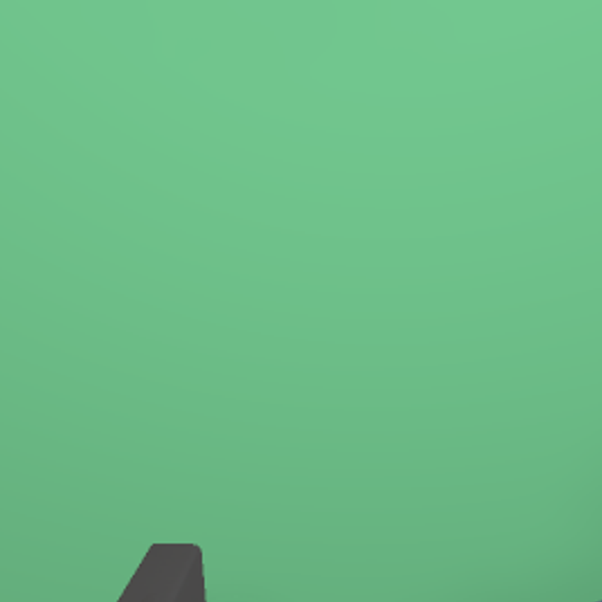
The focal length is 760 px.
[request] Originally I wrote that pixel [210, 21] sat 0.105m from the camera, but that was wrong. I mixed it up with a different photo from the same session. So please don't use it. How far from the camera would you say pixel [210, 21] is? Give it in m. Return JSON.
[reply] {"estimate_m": 0.125}
